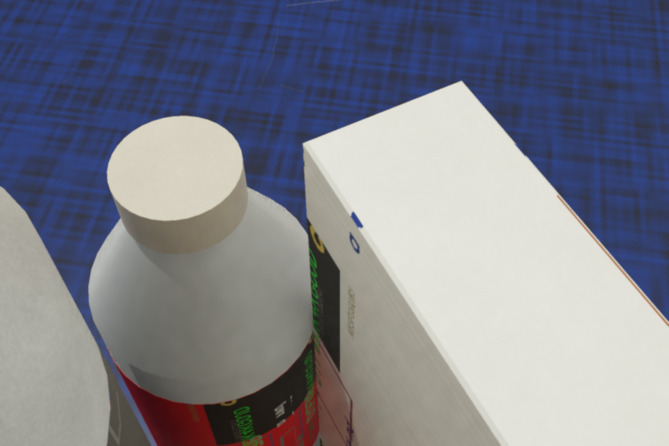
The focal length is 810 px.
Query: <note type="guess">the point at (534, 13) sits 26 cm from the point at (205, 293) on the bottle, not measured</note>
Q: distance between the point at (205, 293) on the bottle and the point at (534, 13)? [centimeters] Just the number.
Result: 30.8
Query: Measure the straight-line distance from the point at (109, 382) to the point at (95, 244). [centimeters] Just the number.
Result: 20.8
